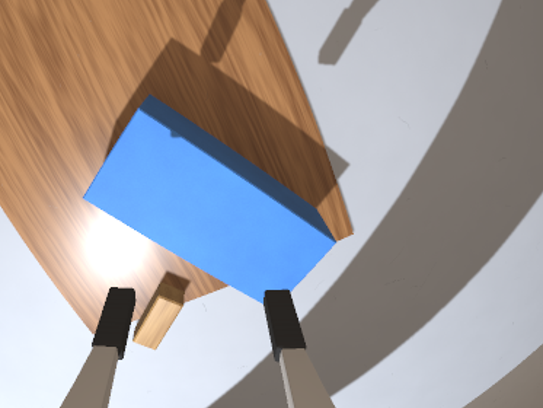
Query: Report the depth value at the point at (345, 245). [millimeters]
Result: about 296 mm
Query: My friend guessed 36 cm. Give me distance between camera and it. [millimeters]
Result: about 296 mm
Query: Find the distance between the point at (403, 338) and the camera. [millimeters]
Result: about 351 mm
